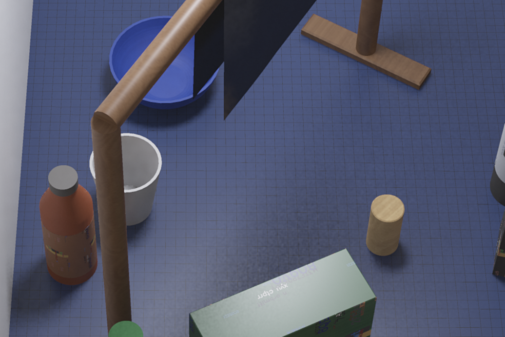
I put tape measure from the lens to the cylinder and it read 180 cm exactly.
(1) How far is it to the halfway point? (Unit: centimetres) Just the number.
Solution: 90
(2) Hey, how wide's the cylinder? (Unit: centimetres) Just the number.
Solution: 3
